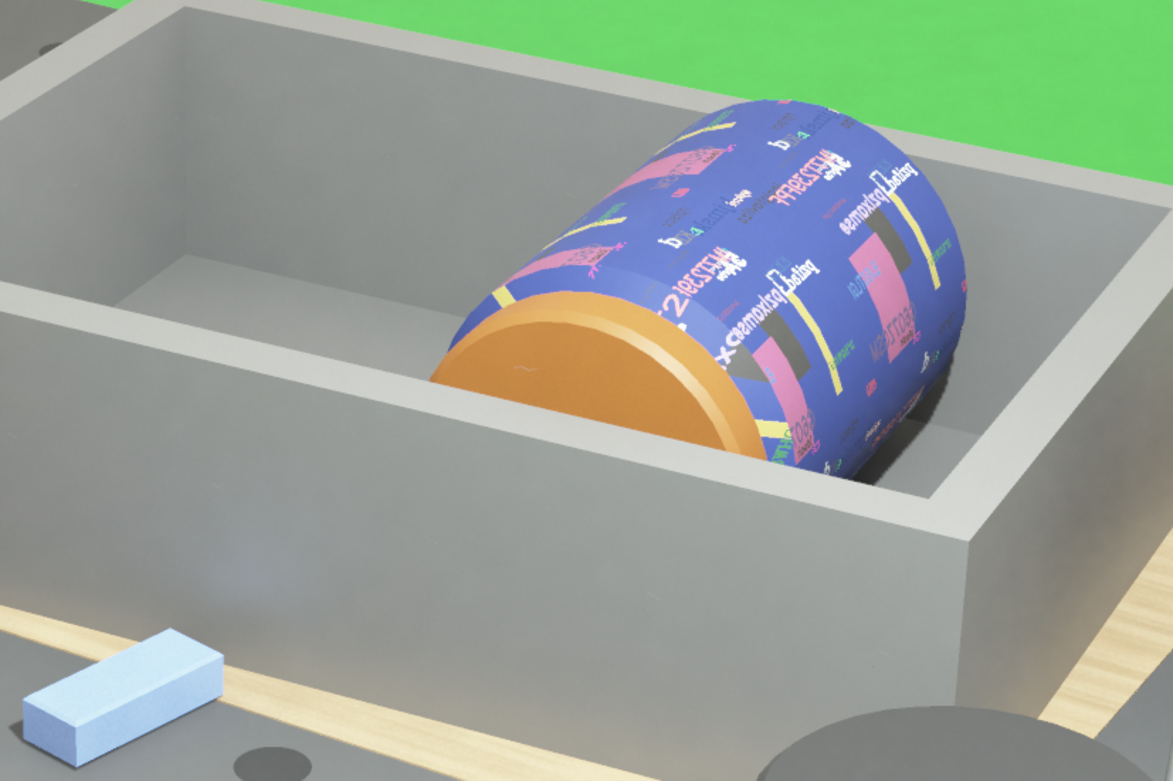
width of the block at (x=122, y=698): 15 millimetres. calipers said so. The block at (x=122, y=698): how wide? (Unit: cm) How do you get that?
Actual size ≈ 1.5 cm (from the question)
So the width is 1.5 cm.
